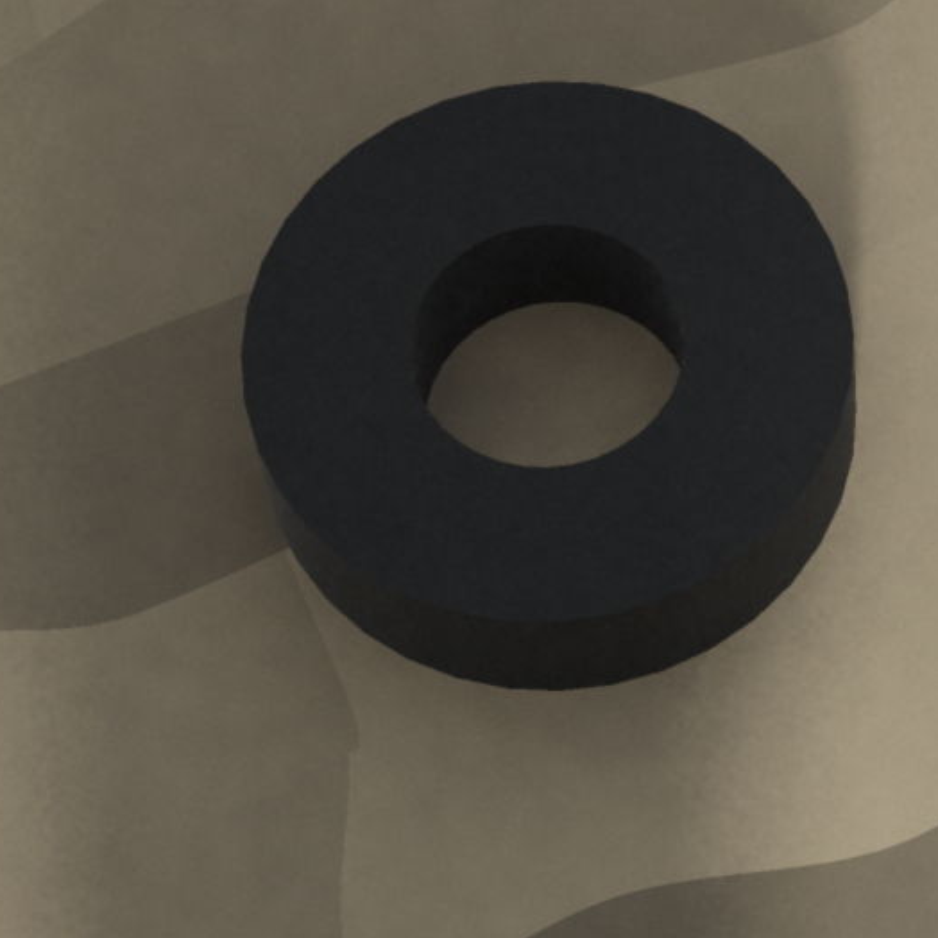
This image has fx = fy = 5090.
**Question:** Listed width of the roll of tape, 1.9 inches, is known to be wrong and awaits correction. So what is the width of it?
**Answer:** 2.8 inches

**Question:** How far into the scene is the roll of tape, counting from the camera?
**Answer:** 23.6 inches

